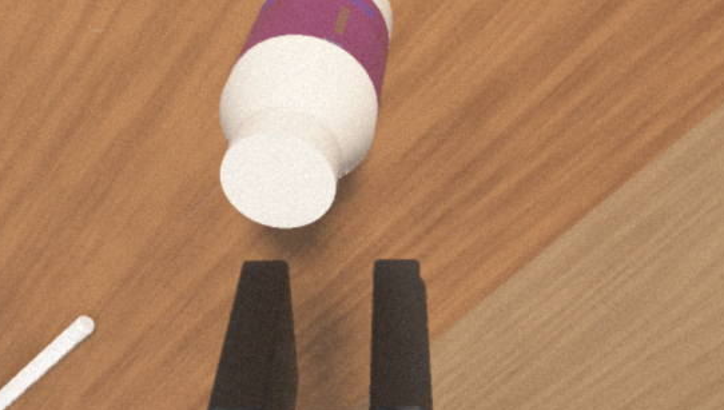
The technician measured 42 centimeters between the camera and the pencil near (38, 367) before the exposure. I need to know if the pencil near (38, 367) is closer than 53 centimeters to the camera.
yes

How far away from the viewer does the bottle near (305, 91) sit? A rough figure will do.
23 centimeters

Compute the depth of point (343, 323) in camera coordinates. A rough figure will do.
39 centimeters

